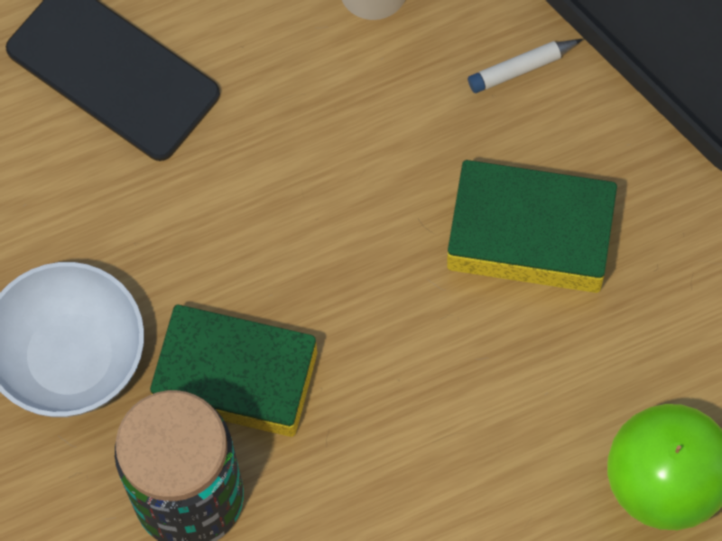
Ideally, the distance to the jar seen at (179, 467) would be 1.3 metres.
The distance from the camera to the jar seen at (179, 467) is 1.46 metres.
